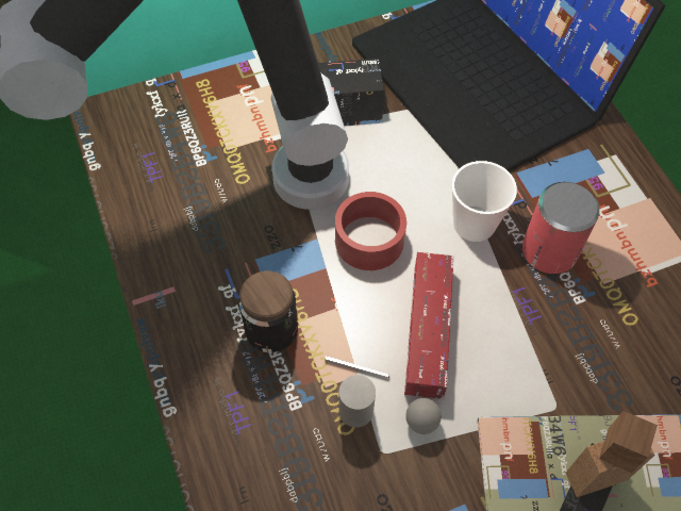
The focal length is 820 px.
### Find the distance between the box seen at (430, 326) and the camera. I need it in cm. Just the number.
100

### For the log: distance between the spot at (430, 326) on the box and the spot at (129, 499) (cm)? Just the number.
104

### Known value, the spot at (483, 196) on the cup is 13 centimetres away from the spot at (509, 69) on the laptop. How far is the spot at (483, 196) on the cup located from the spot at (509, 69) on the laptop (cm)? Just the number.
13

